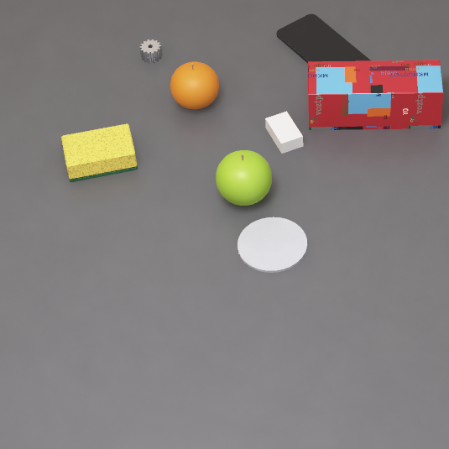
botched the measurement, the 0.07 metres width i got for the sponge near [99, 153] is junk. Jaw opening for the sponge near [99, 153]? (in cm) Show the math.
Distance from the camera: about 188.0 cm
Edge pixels: (65, 159), (132, 146)
Size in the image = sqrt((132 - 65)^2 + (159 - 146)^2) = 68 px
Focal length: about 1320 px
True size = distance from the camera * size in the image / focal length = 188.0 * 68 / 1320 = 9.7 cm
